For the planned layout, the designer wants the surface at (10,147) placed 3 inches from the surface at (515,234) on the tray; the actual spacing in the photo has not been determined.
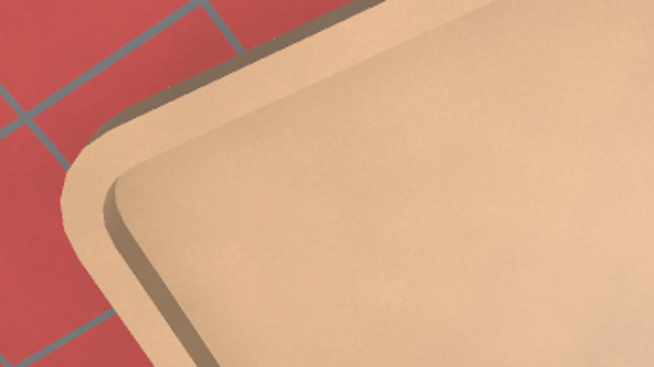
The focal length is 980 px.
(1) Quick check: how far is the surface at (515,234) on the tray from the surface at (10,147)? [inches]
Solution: 4 inches
